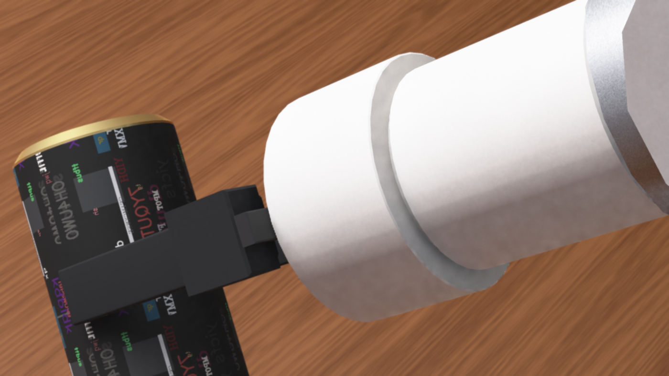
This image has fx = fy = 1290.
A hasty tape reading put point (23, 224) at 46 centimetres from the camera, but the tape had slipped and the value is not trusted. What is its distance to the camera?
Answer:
105.6 centimetres
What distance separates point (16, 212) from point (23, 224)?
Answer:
1.9 centimetres
